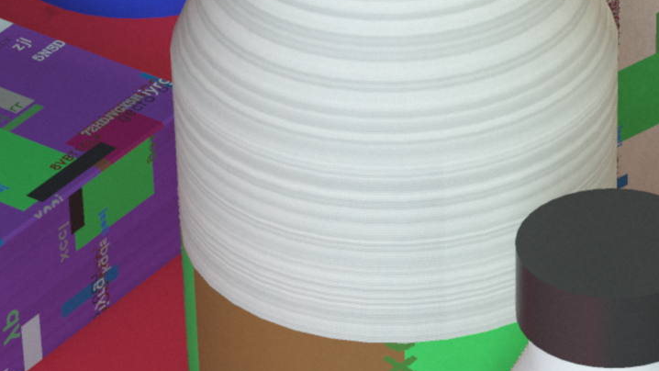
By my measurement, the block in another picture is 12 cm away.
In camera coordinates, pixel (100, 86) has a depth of 100.5 cm.
